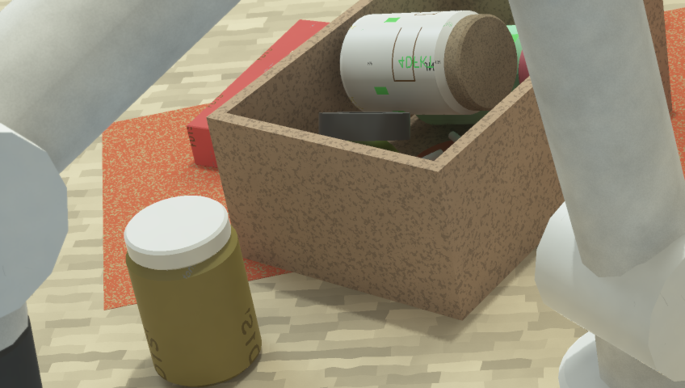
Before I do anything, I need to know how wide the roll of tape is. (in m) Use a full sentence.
For the roll of tape, the width is 0.02 m.
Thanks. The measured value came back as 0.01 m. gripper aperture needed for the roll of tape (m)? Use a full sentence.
Width-wise, the roll of tape comes in at 0.01 m.
